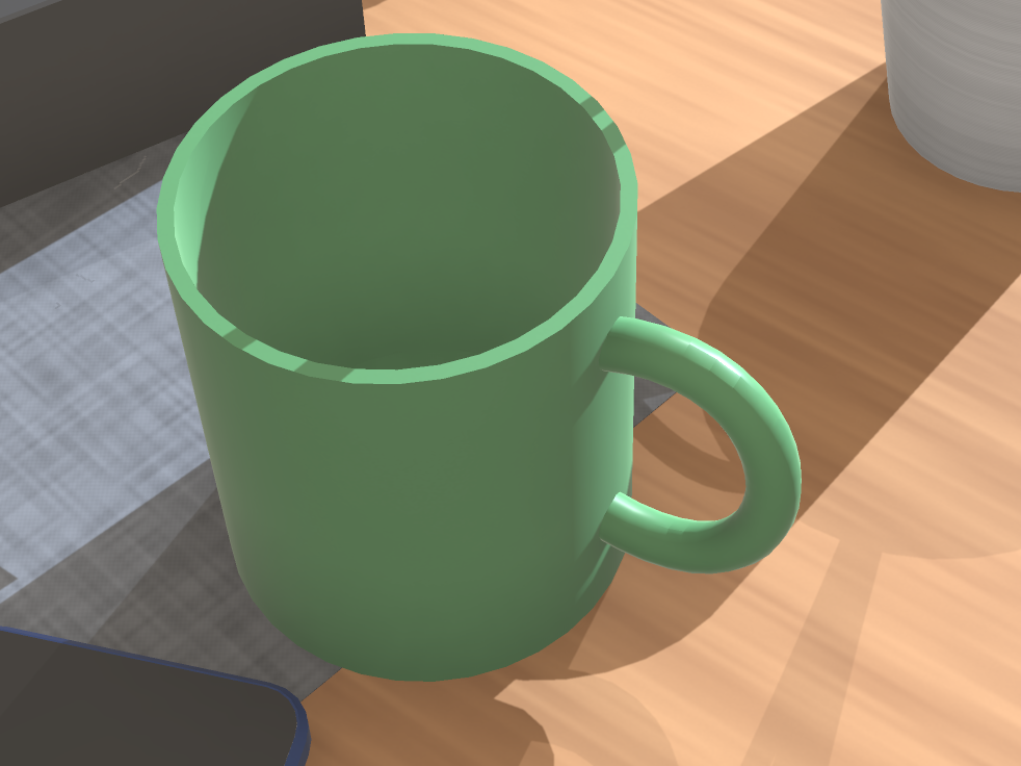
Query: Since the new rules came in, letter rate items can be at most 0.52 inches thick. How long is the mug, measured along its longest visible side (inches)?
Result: Around 4.8 inches.
